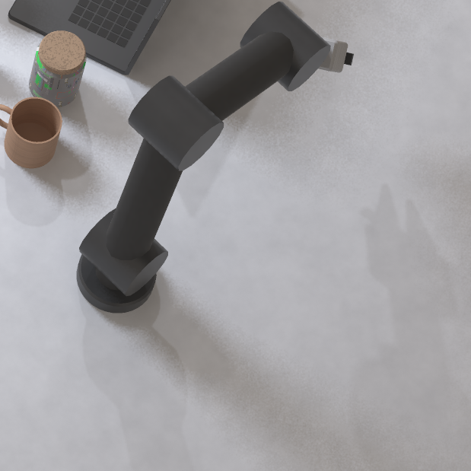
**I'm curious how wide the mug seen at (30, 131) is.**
0.1 m

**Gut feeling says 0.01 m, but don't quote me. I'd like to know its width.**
0.1 m

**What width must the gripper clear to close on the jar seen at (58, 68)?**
0.09 m

